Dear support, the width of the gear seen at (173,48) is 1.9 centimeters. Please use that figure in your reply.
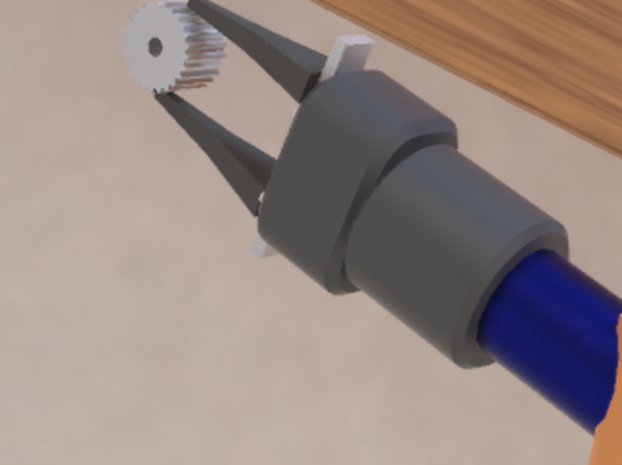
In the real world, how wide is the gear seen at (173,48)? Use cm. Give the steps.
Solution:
Actual span = 1.9 cm (as stated)
So the width is 1.9 cm.
